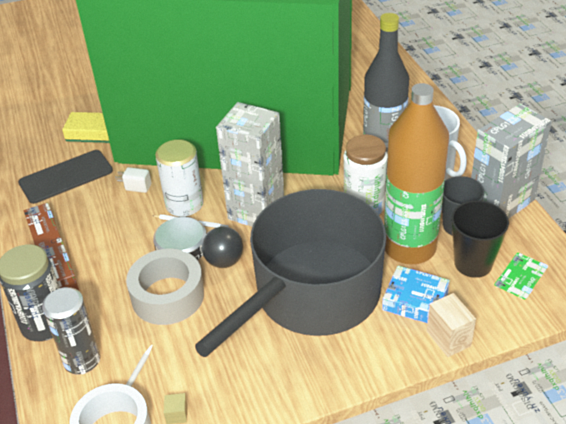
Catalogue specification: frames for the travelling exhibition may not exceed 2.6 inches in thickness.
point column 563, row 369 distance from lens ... 89 inches
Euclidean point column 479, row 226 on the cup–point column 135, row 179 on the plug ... 23 inches
